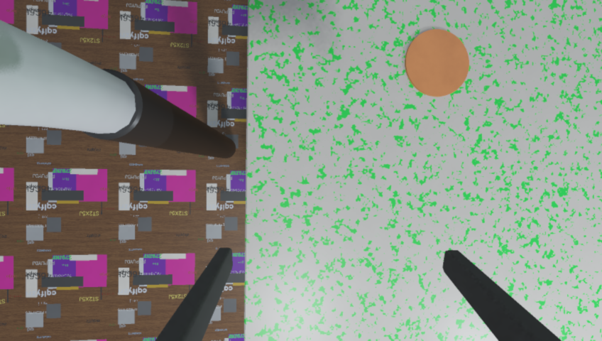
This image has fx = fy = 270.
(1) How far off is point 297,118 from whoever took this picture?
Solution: The depth is 386 millimetres.
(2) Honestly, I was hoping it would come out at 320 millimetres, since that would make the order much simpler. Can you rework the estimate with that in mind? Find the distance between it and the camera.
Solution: I'd estimate 386 millimetres.
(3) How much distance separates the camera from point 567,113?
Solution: Depth: 424 millimetres.
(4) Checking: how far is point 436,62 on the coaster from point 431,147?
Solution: Approximately 124 millimetres.
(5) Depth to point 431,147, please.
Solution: I'd estimate 404 millimetres.
